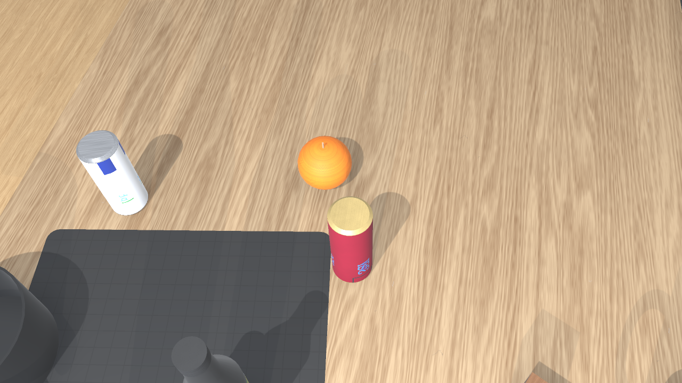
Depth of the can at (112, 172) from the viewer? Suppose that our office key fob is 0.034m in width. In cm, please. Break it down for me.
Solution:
Physical size ≈ 5.2 cm
Edge pixels: (96, 184), (130, 161)
Size in the image = √((130 - 96)² + (184 - 161)²) = 41 px
Focal length ≈ 600 px
Distance = focal length · physical size / size in the image = 600 · 5.2 / 41 = 76.1 cm
